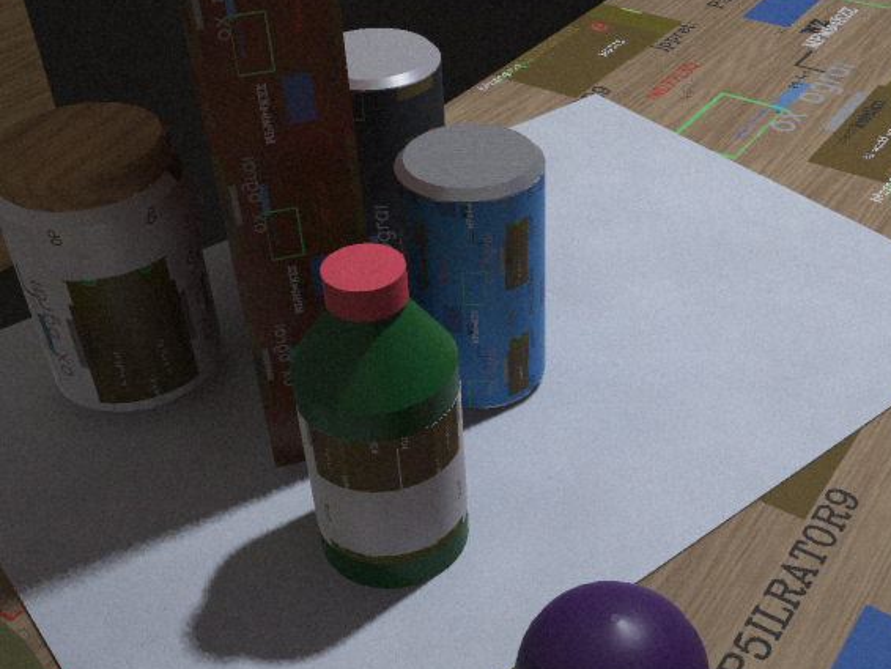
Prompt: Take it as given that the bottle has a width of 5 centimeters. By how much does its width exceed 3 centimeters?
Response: 2 centimeters

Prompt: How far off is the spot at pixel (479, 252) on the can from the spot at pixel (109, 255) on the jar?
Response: 13 centimeters

